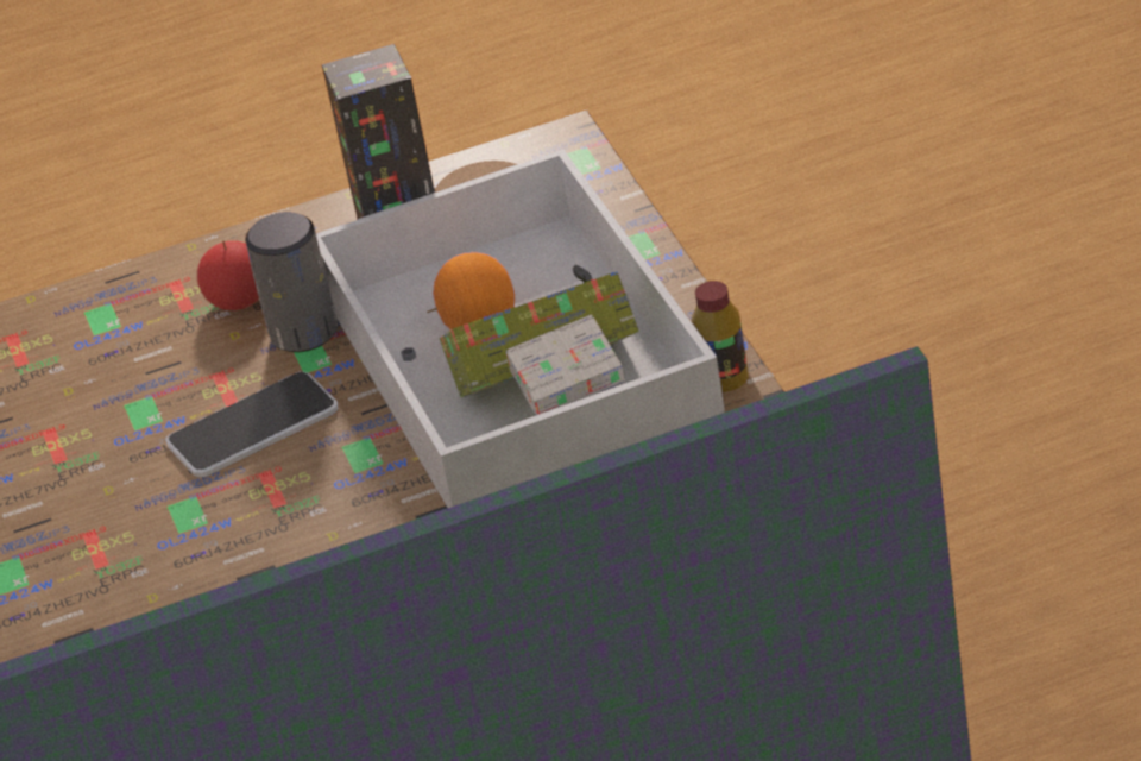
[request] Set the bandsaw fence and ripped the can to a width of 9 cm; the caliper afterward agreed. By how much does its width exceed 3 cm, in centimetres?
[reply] 6 cm
